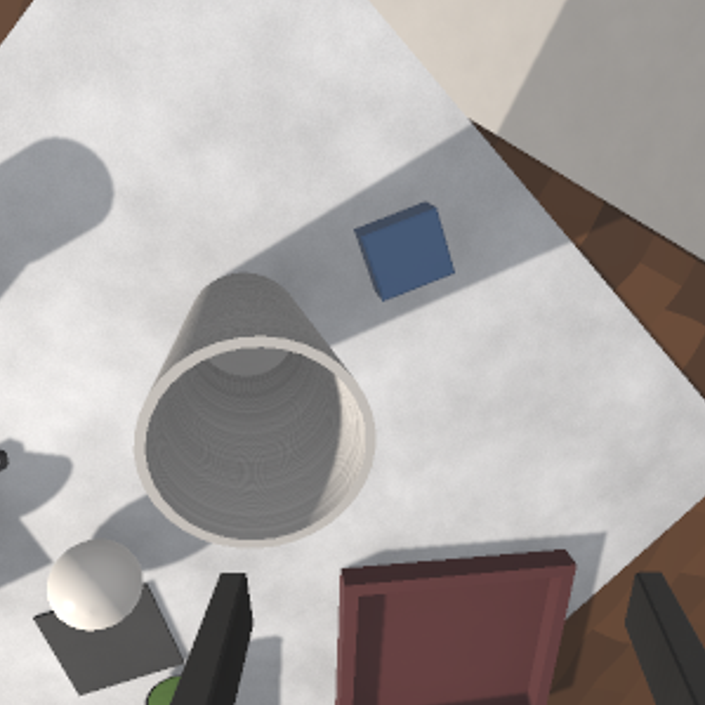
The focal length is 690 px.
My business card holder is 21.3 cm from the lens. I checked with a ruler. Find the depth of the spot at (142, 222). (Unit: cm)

27.6 cm

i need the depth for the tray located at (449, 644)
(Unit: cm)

37.7 cm

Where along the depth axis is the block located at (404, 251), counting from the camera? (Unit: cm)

27.9 cm

